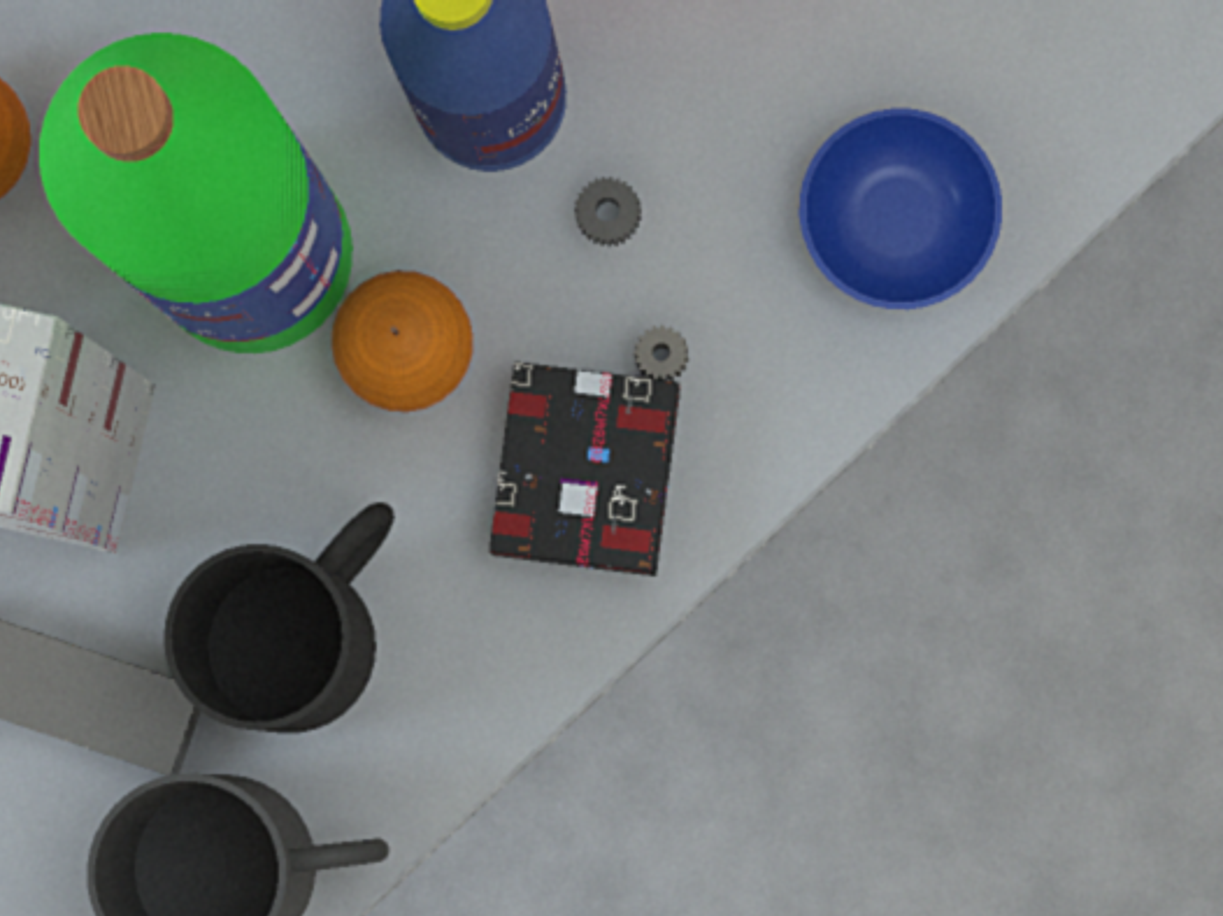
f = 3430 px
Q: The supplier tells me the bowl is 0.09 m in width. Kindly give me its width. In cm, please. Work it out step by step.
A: Physical size = 9.0 cm (from the question)
There's nothing to calculate: the width is 9.0 cm.
